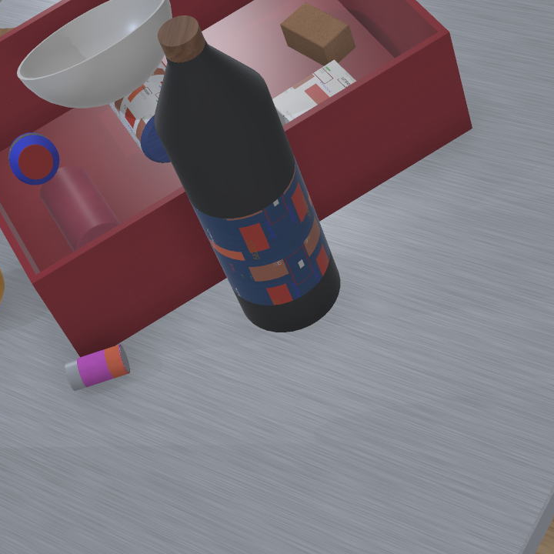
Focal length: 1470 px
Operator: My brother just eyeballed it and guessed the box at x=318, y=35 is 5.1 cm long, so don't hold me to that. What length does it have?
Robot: Around 6.9 cm, longest side.
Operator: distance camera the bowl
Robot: Somewhere near 126.6 cm.
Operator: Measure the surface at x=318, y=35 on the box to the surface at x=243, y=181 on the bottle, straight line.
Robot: I'd say 34.8 cm.
